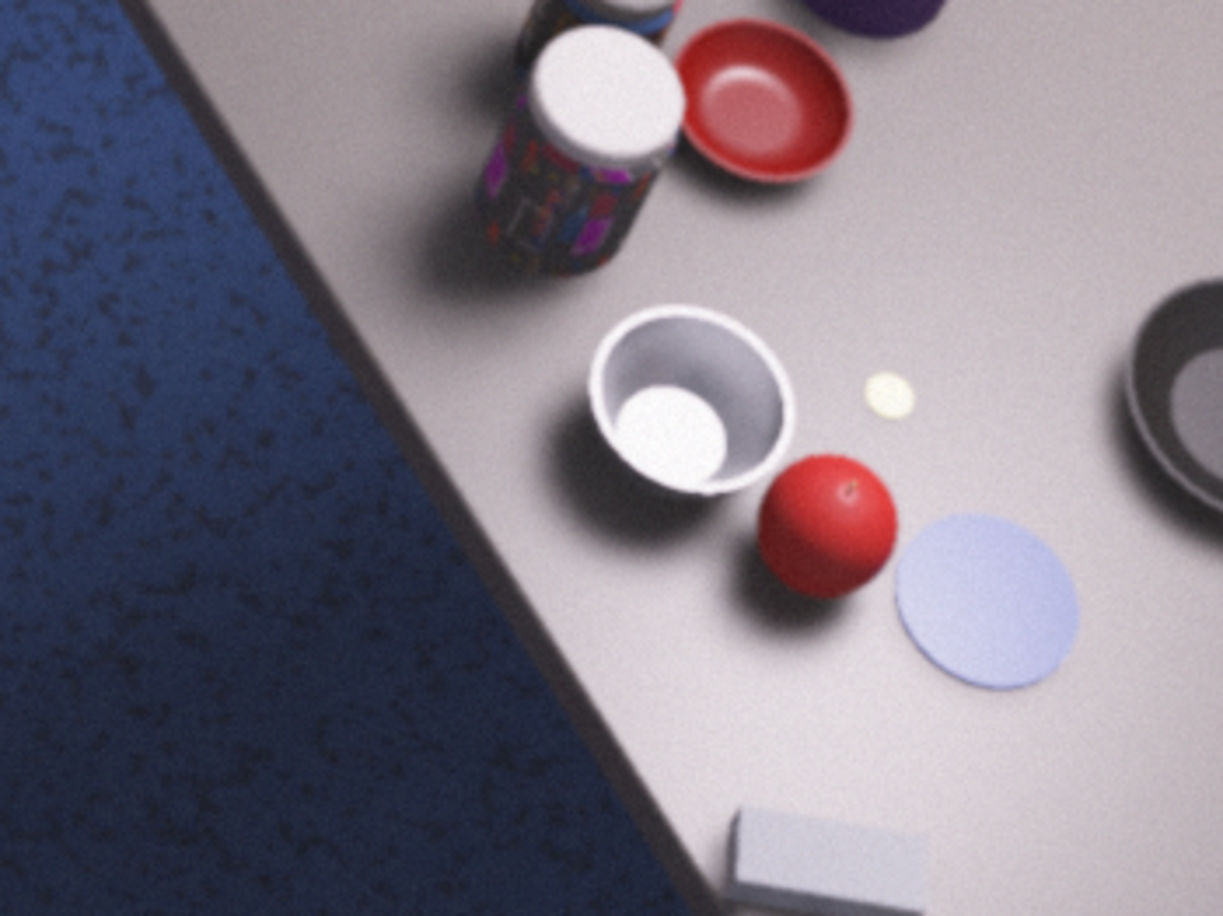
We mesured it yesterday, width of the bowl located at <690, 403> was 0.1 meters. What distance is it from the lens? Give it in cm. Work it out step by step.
Real span = 10.0 cm (given)
Edge pixels: (592, 403), (791, 403)
Apparent span = 791 - 592 = 199 px
Focal length ≈ 4850 px
Distance = focal length * real span / apparent span = 4850 * 10.0 / 199 = 243.7 cm
